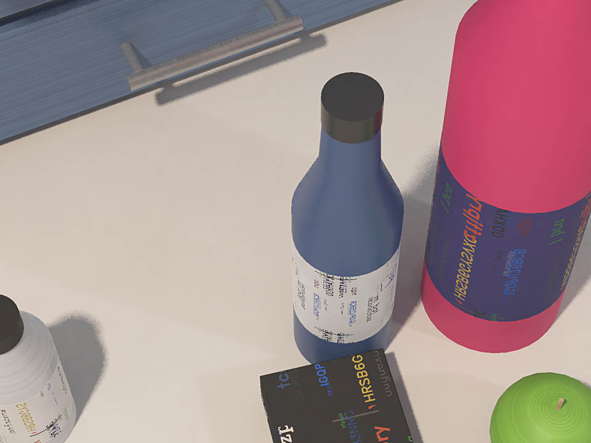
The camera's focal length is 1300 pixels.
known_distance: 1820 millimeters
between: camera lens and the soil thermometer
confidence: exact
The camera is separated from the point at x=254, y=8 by 884 millimeters.
